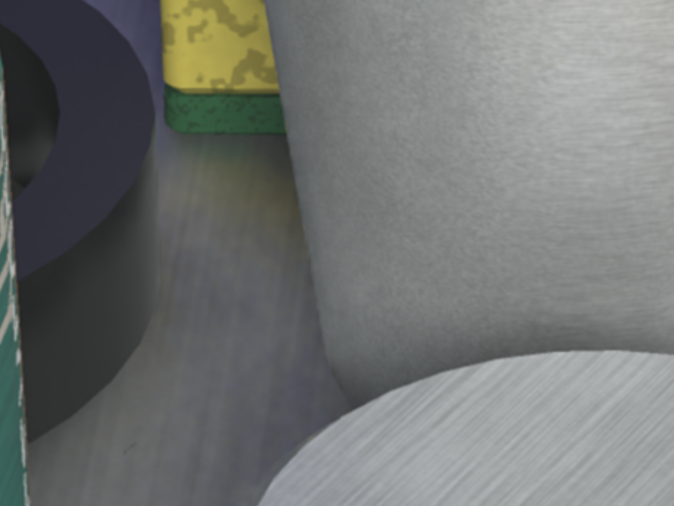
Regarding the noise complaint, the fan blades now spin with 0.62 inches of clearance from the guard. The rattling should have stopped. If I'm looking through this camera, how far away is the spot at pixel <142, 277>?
I'd estimate 19.5 inches.
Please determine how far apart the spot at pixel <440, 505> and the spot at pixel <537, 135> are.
About 1.9 inches apart.
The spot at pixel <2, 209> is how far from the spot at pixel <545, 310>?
My estimate is 4.3 inches.
